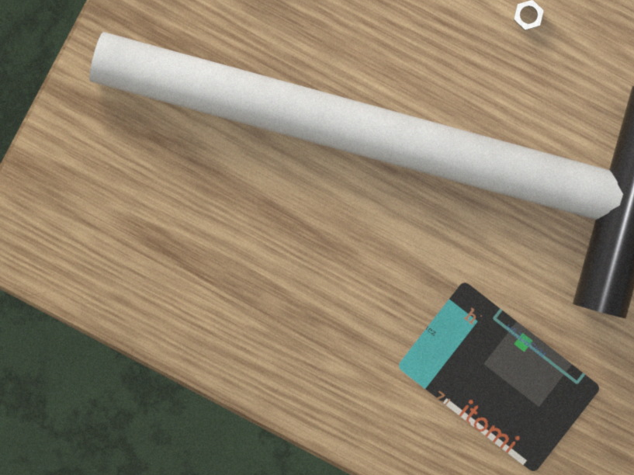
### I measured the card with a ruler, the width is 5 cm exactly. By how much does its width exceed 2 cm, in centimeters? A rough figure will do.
3 cm.

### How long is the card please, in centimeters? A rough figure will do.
~8 cm.

